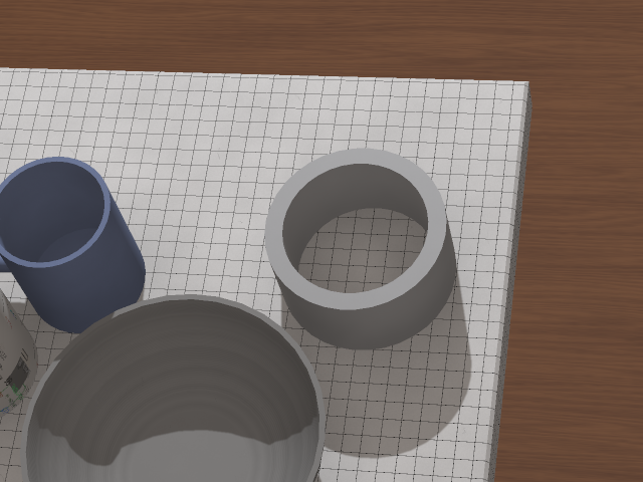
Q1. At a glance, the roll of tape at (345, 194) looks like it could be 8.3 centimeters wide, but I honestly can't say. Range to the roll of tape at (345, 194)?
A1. 110.8 centimeters.

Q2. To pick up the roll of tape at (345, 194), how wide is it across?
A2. 9.3 centimeters.

